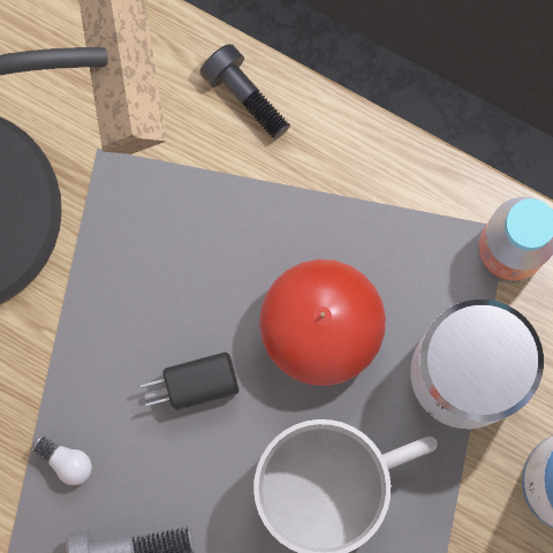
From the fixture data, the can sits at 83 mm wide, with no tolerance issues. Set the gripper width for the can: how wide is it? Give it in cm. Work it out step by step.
True span = 8.3 cm (your figure)
Answer: 8.3 cm
